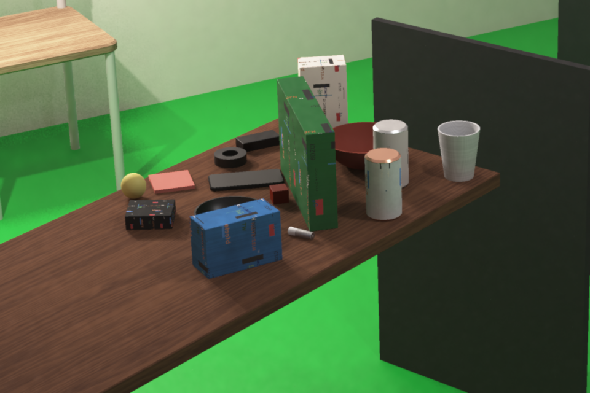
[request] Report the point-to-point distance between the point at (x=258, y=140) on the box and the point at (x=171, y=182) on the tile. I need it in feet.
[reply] 0.8 ft
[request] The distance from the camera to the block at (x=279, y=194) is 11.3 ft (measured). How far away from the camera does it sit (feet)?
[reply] 11.3 ft
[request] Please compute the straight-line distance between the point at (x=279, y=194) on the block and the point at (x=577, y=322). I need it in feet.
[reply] 2.8 ft
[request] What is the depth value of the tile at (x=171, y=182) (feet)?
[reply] 11.6 ft
